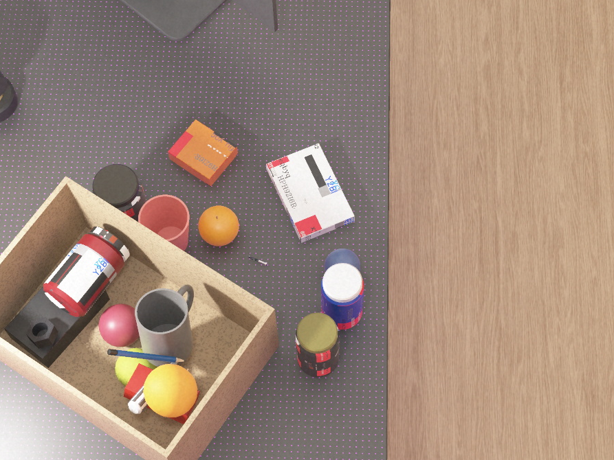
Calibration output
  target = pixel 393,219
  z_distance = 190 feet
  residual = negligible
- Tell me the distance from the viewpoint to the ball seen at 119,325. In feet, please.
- 6.4 feet
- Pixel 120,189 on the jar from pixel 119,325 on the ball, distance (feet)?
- 0.7 feet
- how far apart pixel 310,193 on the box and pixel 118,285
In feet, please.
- 1.1 feet
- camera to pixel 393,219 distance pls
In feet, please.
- 190 feet can't be right. It looks like about 9.3 feet.
